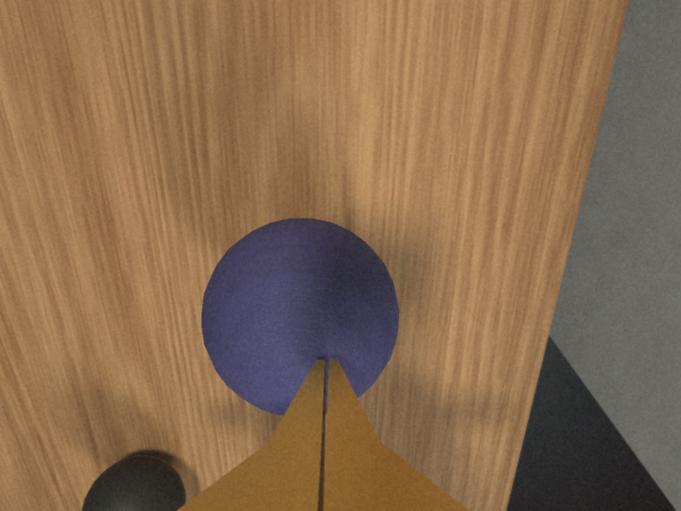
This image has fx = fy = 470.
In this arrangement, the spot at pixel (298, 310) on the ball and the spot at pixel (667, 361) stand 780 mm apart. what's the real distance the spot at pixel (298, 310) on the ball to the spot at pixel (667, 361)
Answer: 780 mm.
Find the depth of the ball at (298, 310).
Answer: 152 mm.
